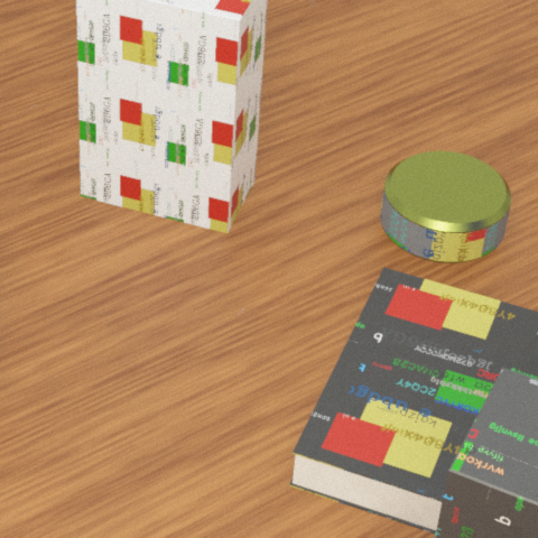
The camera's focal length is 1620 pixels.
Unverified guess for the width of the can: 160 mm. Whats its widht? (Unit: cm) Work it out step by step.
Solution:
Depth ≈ 107.6 cm
Edge pixels: (383, 194), (506, 219)
Span in pixels = √((506 - 383)² + (219 - 194)²) = 126 px
True span = depth × span in pixels / focal length = 107.6 × 126 / 1620 = 8.4 cm
